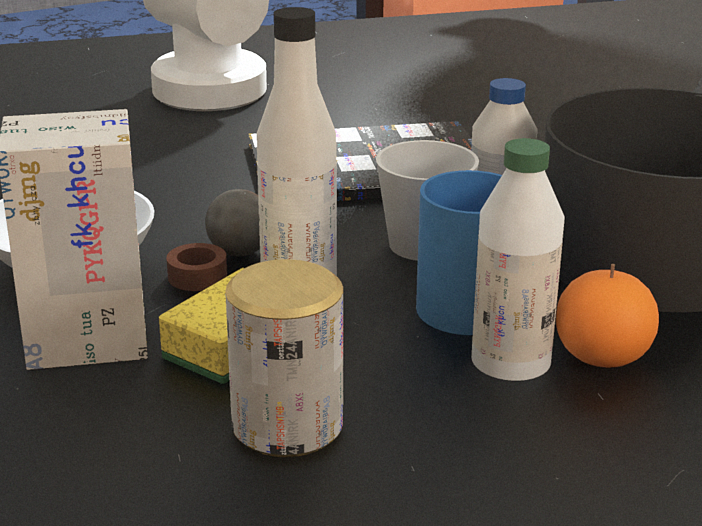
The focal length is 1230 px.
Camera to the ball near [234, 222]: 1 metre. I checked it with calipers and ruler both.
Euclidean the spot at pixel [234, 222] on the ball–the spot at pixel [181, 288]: 0.069 metres
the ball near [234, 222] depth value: 1 metre
